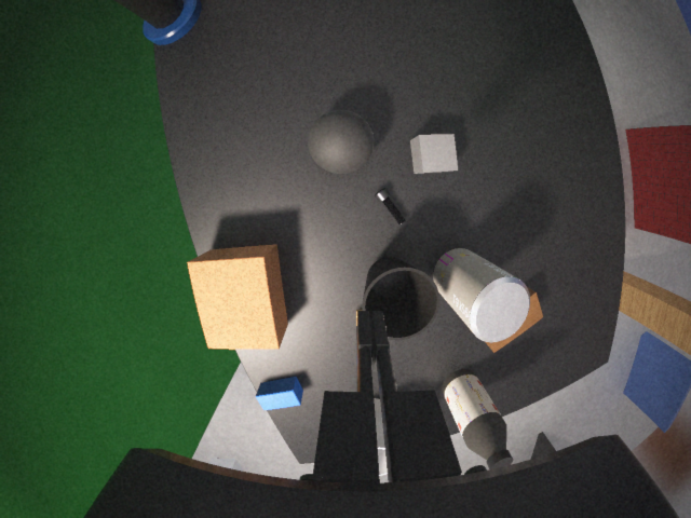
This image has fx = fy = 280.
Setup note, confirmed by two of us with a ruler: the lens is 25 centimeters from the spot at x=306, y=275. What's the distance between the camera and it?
25 centimeters
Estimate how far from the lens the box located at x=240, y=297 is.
20.7 centimeters
